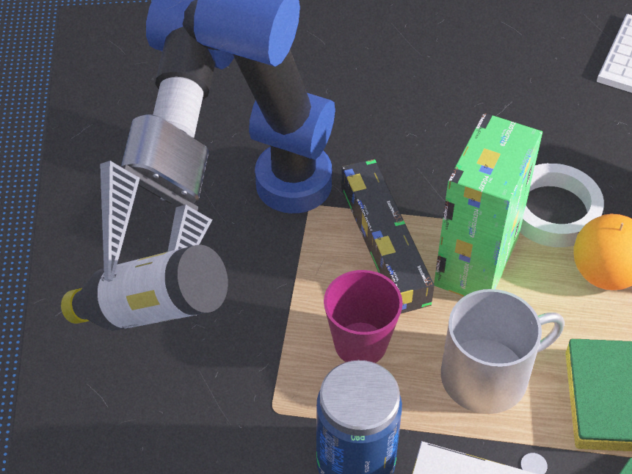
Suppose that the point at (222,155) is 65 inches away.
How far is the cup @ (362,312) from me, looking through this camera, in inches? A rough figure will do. 57
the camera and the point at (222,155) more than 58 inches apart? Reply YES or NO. YES
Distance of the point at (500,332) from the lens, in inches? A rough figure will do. 56
